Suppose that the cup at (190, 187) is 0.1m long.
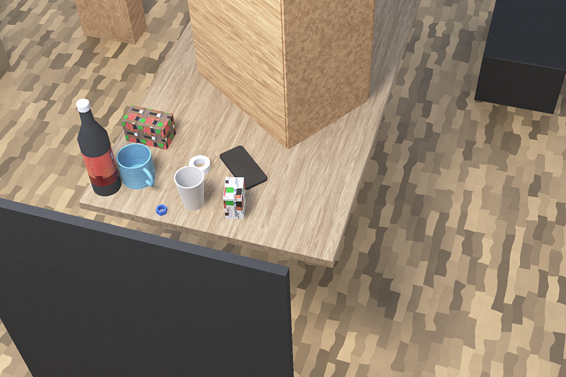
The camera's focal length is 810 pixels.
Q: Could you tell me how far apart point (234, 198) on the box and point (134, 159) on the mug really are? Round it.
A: ~0.3m
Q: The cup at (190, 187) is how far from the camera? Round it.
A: ~1.8m
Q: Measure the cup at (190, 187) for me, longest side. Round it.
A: 0.1m
